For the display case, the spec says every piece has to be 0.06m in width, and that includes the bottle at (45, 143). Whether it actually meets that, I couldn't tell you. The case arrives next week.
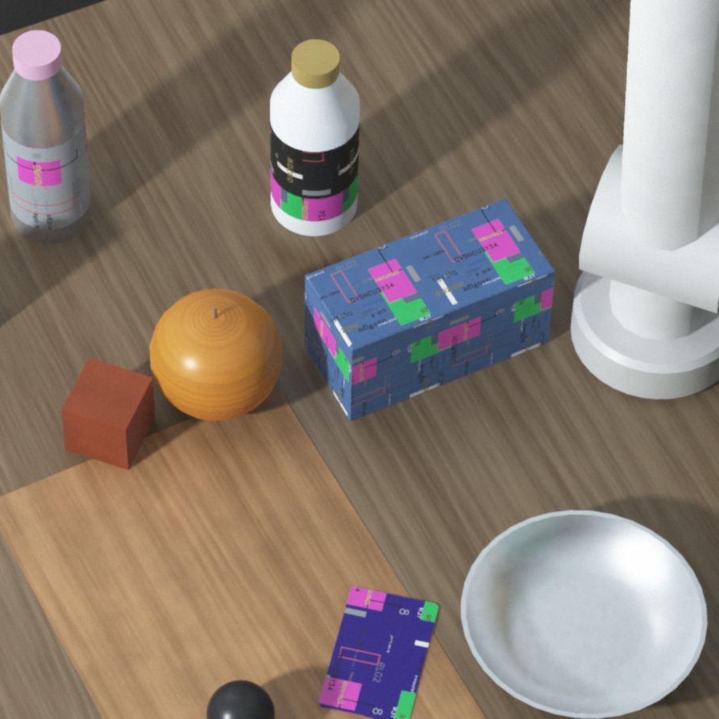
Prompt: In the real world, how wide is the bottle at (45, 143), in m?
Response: That'd be about 0.05m.

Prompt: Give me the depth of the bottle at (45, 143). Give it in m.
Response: 2.07m from the camera.

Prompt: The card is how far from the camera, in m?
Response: 1.96m from the camera.

